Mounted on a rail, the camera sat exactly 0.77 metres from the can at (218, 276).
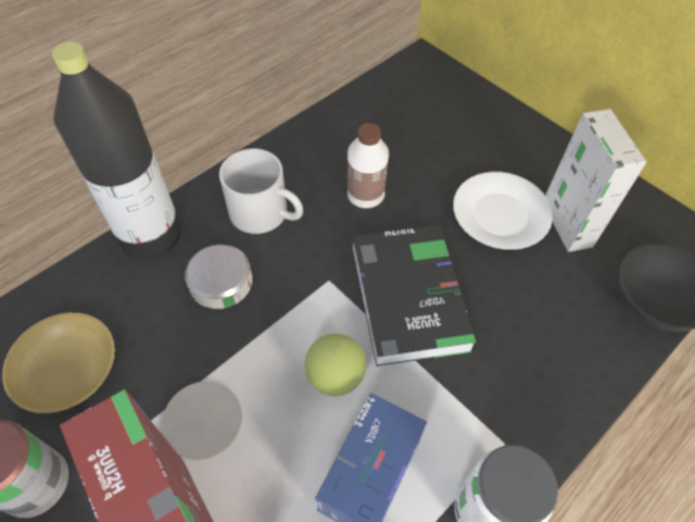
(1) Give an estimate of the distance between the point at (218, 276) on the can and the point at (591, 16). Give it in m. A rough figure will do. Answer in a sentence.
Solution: The 3D distance between the point at (218, 276) on the can and the point at (591, 16) comes to 0.63 metres.
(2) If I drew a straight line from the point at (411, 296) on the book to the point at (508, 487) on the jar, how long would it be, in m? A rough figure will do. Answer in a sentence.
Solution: Going straight from the point at (411, 296) on the book to the point at (508, 487) on the jar covers 0.29 metres.
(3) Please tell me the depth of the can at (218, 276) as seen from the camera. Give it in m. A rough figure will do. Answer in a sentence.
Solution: The range from the camera to the can at (218, 276) is 0.77 metres.
